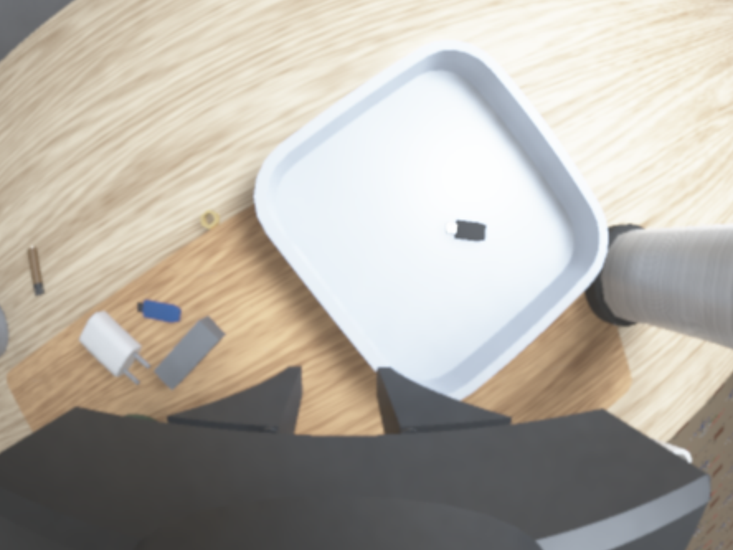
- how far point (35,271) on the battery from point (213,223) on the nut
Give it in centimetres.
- 18.5 cm.
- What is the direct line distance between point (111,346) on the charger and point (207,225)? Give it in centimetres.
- 12.2 cm.
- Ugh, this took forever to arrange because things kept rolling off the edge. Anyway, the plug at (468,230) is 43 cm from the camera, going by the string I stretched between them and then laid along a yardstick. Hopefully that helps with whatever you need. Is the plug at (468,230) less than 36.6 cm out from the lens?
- No.
